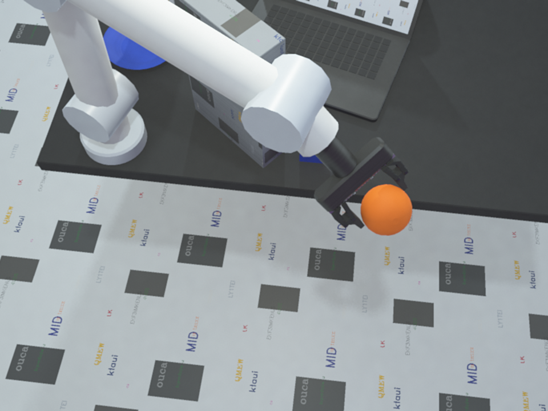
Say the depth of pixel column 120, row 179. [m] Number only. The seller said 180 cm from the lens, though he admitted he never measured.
1.991
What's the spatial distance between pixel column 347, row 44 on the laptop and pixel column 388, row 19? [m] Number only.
0.1
